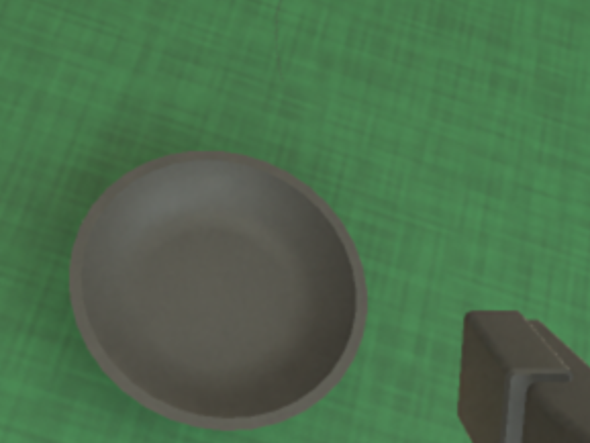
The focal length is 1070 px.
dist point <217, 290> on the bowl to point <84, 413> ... 47 mm
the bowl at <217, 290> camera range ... 281 mm
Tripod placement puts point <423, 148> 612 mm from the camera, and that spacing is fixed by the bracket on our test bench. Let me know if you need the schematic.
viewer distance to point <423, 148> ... 612 mm
